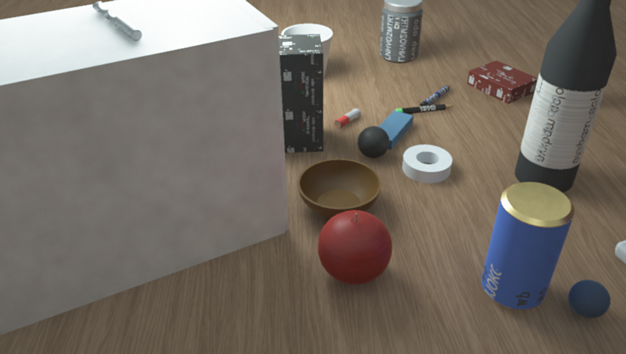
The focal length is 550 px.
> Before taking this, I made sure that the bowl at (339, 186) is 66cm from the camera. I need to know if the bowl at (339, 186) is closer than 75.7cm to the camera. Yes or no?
yes
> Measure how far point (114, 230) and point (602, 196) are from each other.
54.4cm
